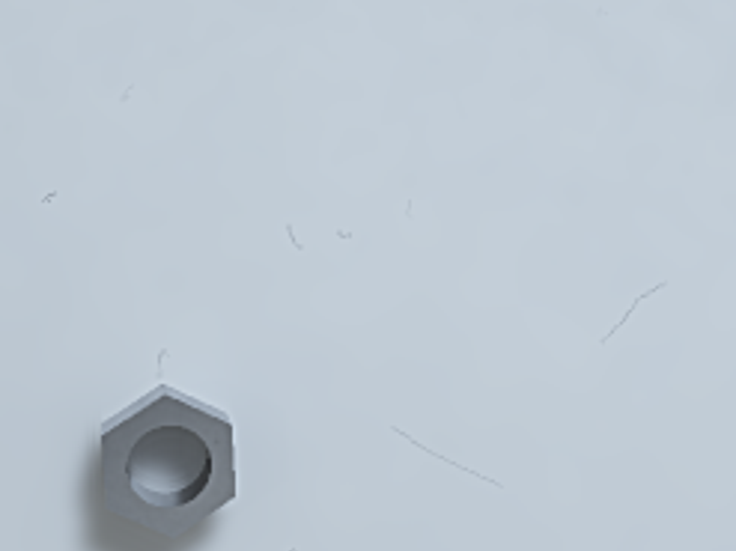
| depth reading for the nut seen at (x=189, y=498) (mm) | 222 |
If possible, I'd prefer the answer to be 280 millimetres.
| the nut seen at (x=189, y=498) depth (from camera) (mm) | 222 |
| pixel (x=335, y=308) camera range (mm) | 229 |
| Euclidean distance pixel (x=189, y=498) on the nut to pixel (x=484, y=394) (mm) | 42 |
